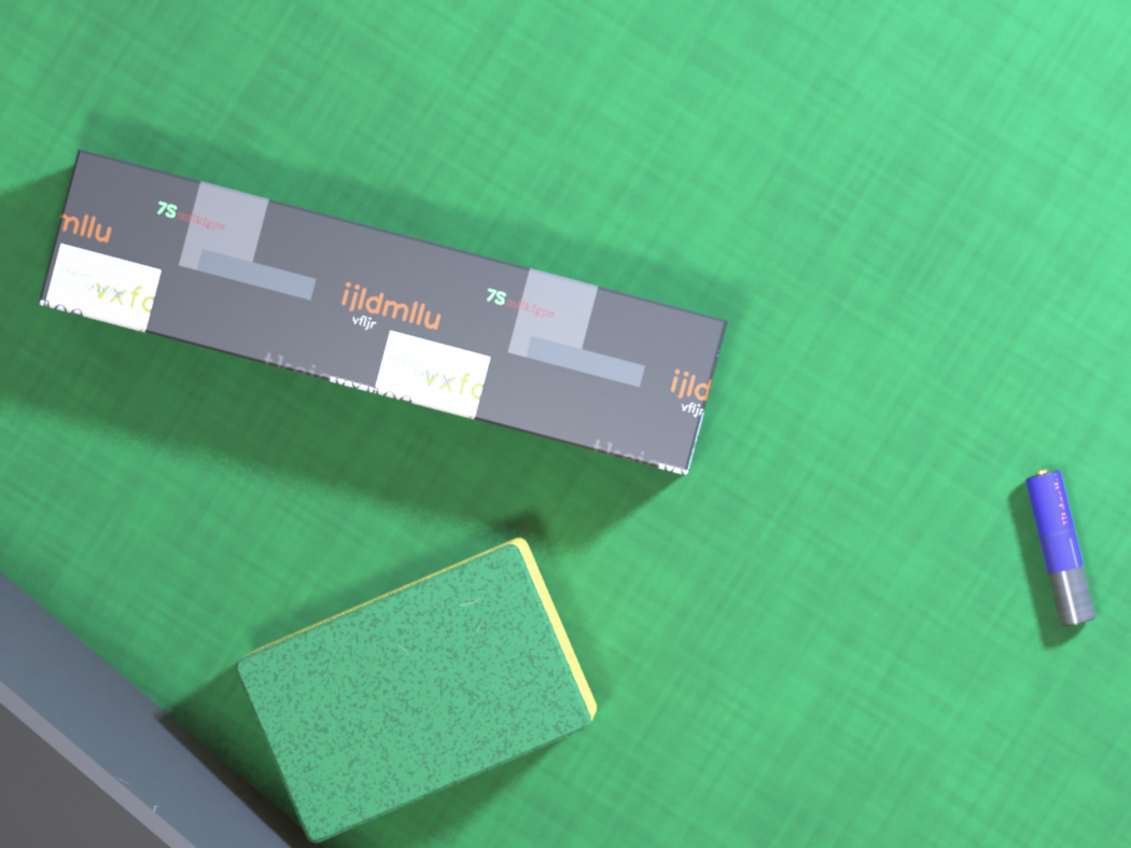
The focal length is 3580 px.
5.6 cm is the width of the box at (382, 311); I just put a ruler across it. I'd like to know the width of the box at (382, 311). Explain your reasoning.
True size ≈ 5.6 cm (your figure)
Answer: 5.6 cm
